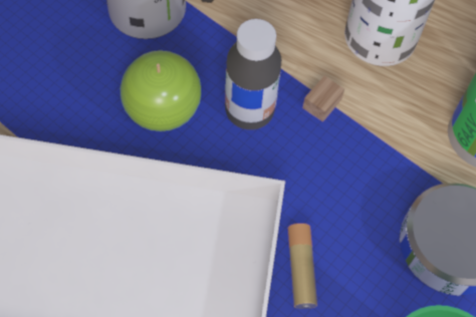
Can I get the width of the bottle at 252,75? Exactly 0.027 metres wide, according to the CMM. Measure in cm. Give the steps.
Actual size ≈ 2.7 cm (given)
No estimate is needed, so the answer is 2.7 cm.
